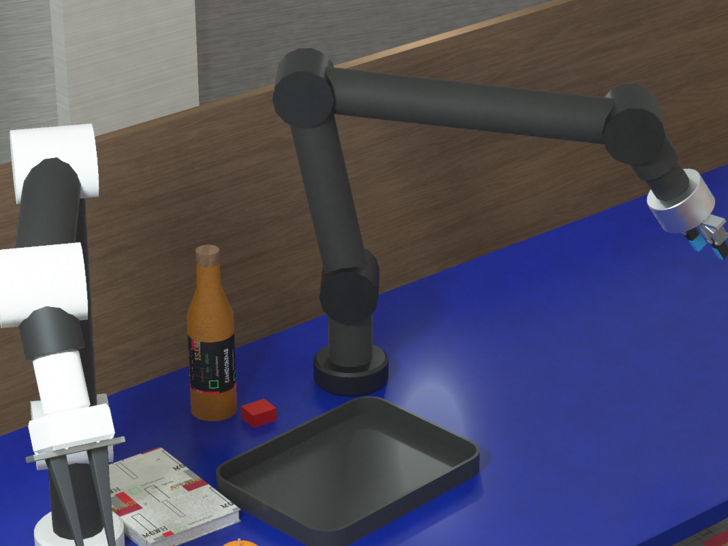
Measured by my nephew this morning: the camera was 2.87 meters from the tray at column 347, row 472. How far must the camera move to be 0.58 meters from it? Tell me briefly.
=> That would be 2.29 meters.
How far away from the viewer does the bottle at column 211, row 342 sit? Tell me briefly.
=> 2.94 meters.
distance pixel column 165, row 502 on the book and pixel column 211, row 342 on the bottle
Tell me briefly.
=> I get 0.25 meters.
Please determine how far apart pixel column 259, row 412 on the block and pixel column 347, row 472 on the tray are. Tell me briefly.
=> It comes to 0.17 meters.
